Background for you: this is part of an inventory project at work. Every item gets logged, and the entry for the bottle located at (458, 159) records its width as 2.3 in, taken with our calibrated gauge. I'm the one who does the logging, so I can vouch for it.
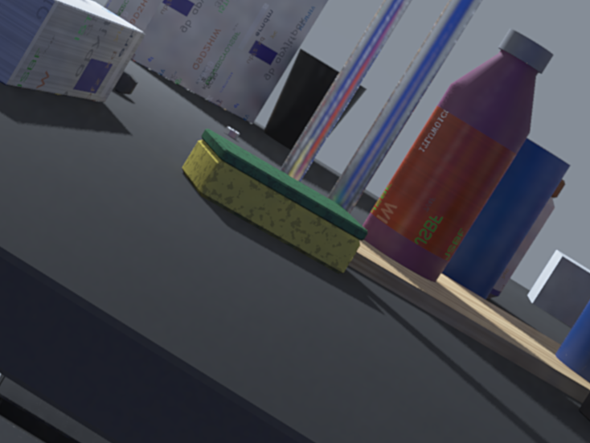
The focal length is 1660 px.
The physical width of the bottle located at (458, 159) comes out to 2.3 in.
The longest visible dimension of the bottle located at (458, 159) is 6.5 in.
